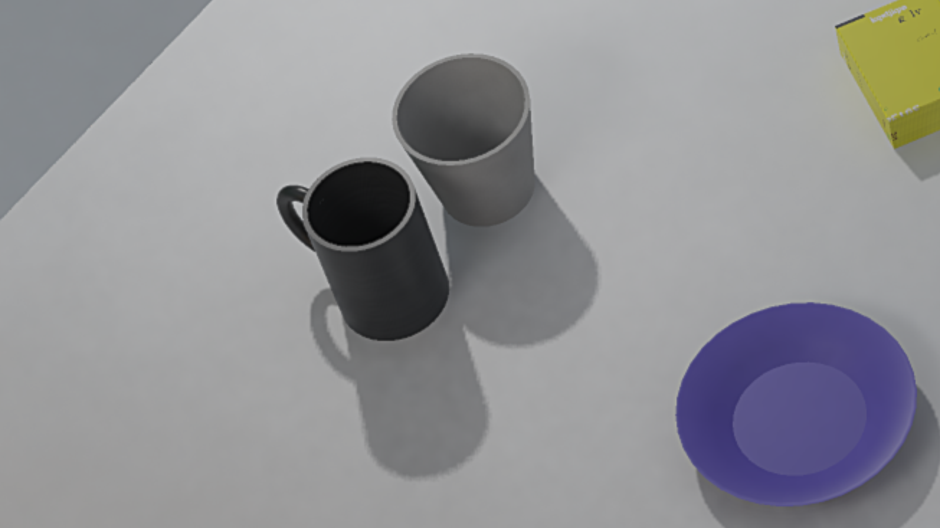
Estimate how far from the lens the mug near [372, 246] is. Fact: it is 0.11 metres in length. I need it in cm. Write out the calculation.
Real size = 11.0 cm (as stated)
Edges: (333, 167), (405, 337)
Size in pixels = sqrt((405 - 333)^2 + (337 - 167)^2) = 185 px
Focal length: about 3640 px
Distance = focal length * real size / size in pixels = 3640 * 11.0 / 185 = 216.4 cm
